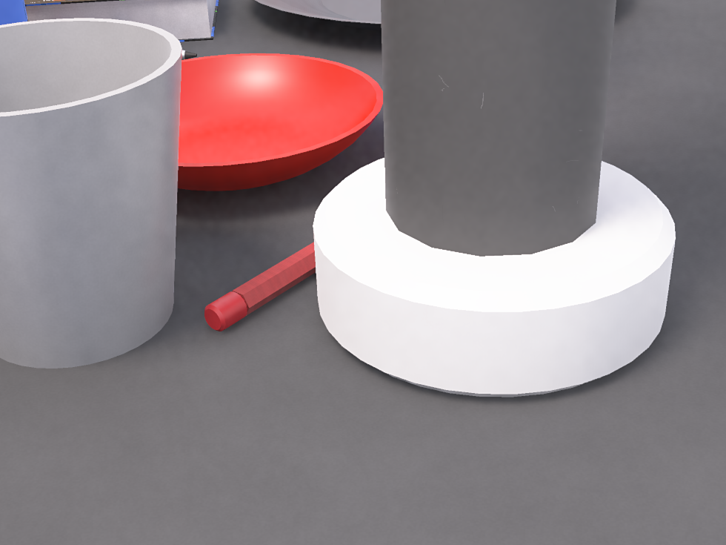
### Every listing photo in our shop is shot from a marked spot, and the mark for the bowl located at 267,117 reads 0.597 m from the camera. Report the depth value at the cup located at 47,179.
about 0.339 m

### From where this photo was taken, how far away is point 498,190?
about 0.352 m

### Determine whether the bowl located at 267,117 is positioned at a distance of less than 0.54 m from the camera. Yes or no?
no

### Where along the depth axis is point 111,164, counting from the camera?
about 0.348 m

